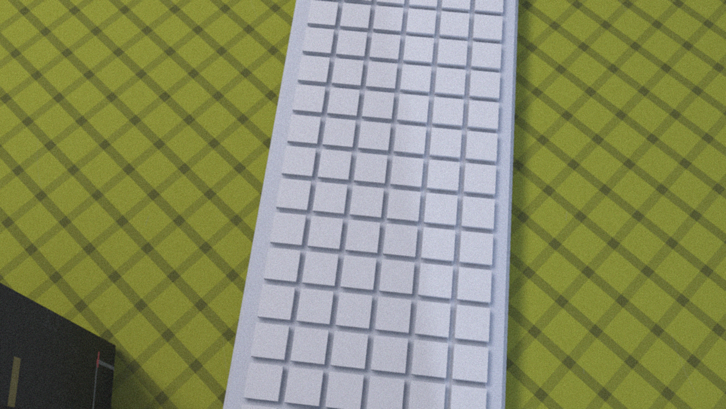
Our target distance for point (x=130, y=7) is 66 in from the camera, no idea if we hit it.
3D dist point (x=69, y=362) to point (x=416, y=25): 9.9 in
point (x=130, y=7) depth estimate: 16.7 in
